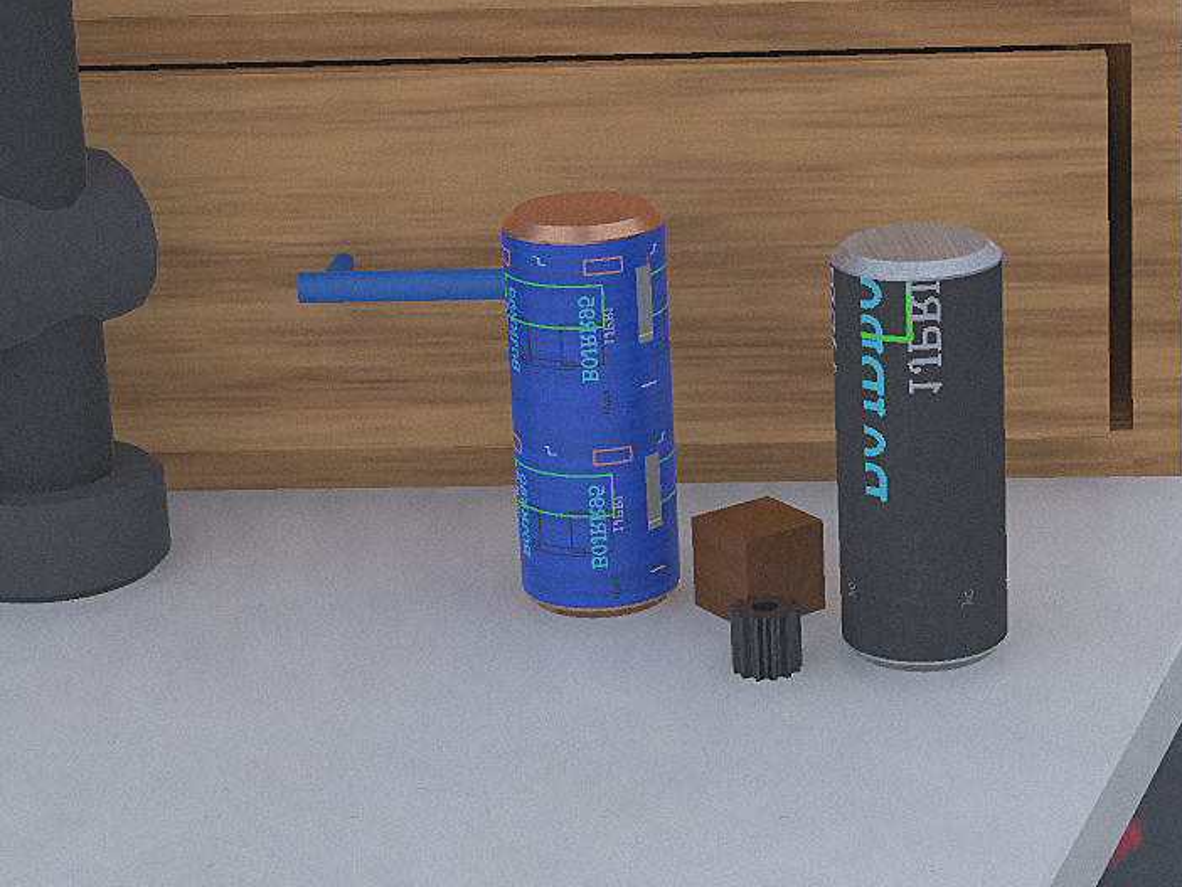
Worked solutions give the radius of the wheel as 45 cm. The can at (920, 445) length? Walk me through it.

Depth ≈ 103.1 cm
Edge pixels: (914, 224), (928, 671)
Size in pixels = √((928 − 914)² + (671 − 224)²) = 447 px
Focal length ≈ 3300 px
Physical size = depth × size in pixels / focal length = 103.1 × 447 / 3300 = 14.0 cm
